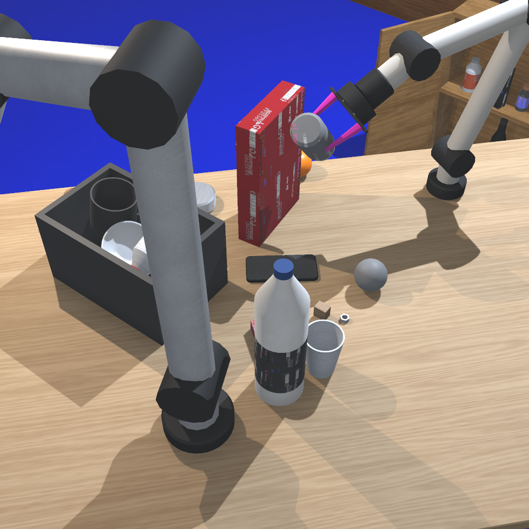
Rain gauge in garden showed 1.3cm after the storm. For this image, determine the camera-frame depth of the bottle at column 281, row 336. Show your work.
True size ≈ 8.5 cm
Opposite edges: (254, 332), (307, 332)
Size in pixels = 307 - 254 = 53 px
Focal length ≈ 710 px
Distance = focal length * true size / size in pixels = 710 * 8.5 / 53 = 113.9 cm
